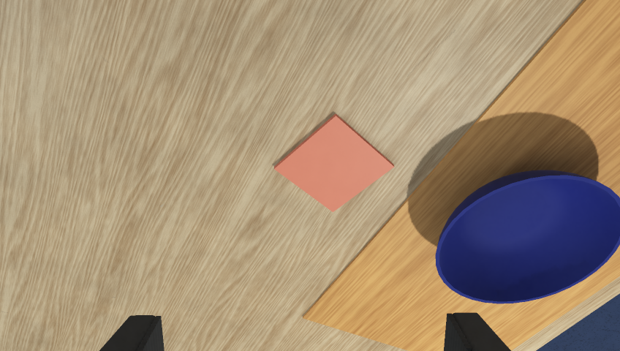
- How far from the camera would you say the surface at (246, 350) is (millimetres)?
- ~509 mm.
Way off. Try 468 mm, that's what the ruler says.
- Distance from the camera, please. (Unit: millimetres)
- 468 mm.
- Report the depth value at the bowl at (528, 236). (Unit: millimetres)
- ~364 mm.
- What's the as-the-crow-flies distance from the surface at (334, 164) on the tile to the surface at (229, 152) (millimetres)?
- ~73 mm.
